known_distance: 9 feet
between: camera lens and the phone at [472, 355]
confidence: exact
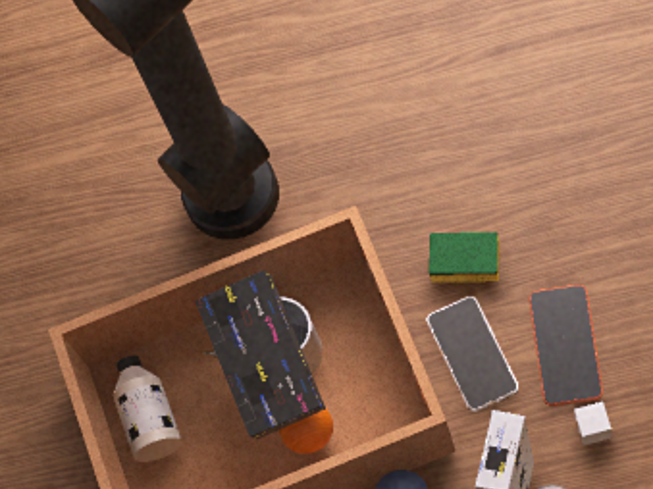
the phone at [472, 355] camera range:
9 feet
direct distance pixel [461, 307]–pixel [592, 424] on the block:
1 foot
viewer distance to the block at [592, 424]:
9 feet
